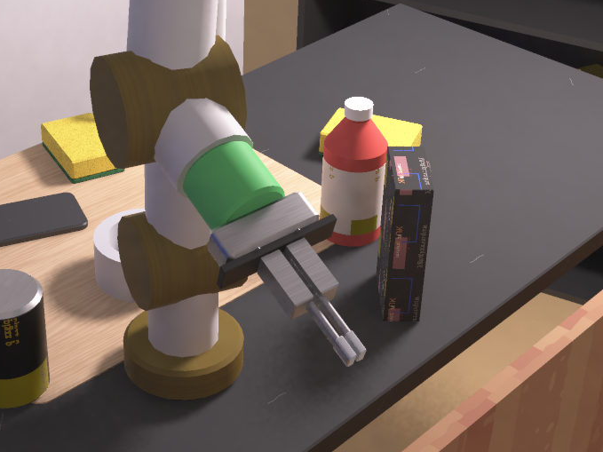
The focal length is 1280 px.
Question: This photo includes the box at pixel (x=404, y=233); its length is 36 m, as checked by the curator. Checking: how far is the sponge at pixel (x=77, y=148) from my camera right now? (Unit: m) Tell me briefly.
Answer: That's 1.51 m.

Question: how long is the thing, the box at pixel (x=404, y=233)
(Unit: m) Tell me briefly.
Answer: Roughly 0.18 m. The 36 m figure must have the wrong number or unit.

